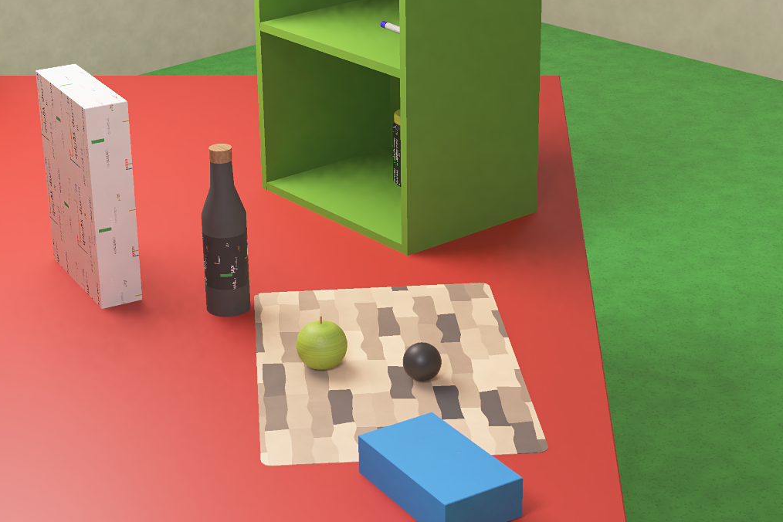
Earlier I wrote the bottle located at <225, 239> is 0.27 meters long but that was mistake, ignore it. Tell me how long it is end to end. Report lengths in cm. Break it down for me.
Distance from the camera ≈ 215.2 cm
Opposite edges: (219, 143), (229, 316)
Apparent size = √((229 - 219)² + (316 - 143)²) = 173 px
Focal length ≈ 1630 px
True size = distance from the camera · apparent size / focal length = 215.2 · 173 / 1630 = 22.8 cm
